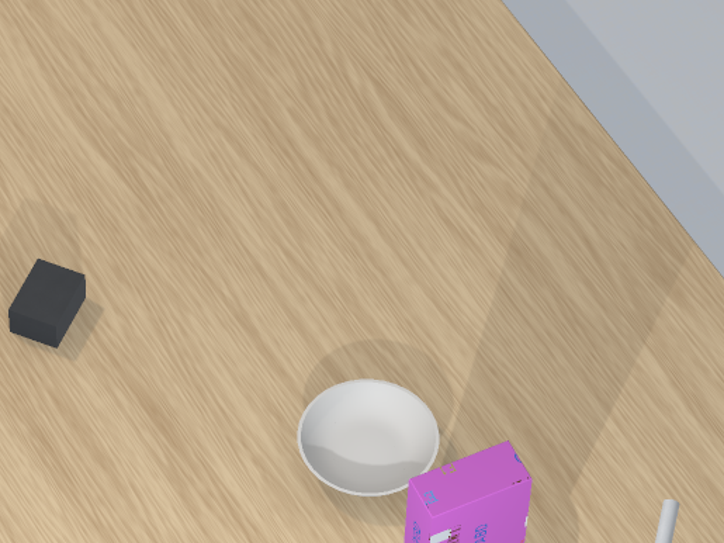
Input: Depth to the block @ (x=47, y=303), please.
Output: approximately 3.38m
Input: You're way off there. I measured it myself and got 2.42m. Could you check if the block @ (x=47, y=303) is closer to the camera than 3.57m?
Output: yes
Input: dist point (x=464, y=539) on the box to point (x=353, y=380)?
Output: approximately 0.19m
